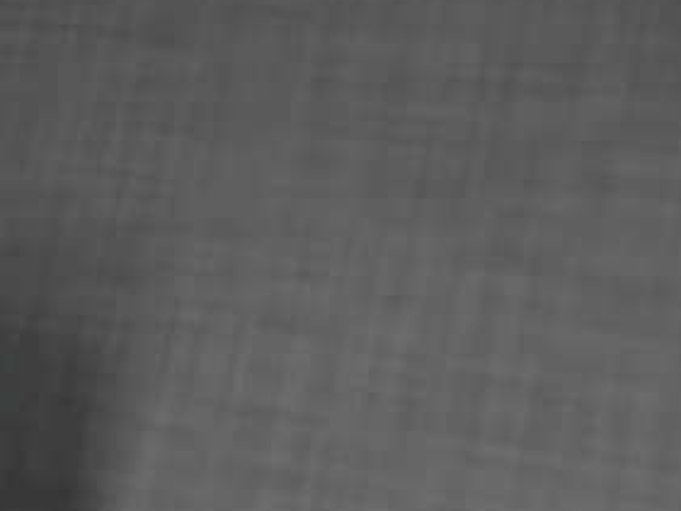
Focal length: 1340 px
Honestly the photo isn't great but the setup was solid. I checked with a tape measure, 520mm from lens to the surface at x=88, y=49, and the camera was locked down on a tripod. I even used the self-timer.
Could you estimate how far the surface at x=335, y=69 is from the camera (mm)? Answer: 478mm
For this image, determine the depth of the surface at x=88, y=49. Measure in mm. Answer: 520mm
